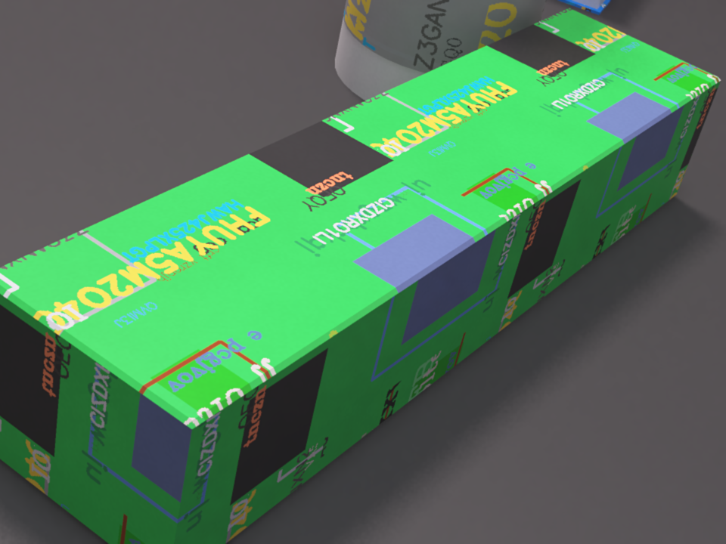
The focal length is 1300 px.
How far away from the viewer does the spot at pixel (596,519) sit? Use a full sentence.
The depth of the spot at pixel (596,519) is 247 millimetres.
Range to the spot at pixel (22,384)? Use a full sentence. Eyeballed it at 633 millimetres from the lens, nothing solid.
The distance from the camera to the spot at pixel (22,384) is 217 millimetres.
